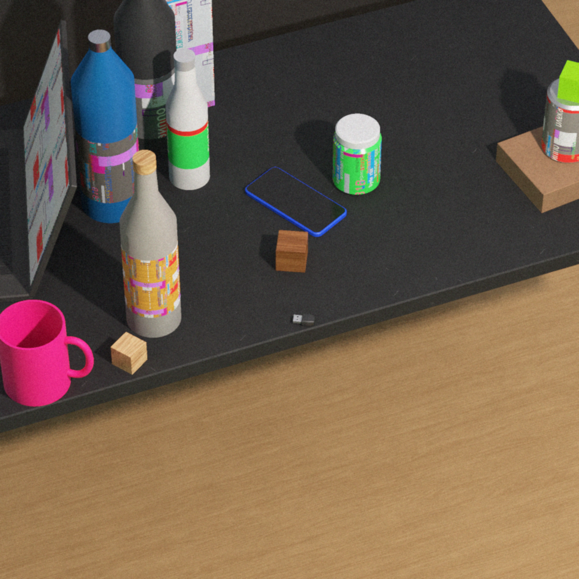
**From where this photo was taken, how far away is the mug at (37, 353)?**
~3 m

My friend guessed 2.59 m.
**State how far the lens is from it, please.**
~3 m

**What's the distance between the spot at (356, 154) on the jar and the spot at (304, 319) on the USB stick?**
~0.28 m

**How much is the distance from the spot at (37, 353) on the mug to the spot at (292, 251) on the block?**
~0.42 m

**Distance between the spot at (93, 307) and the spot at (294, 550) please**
~0.93 m

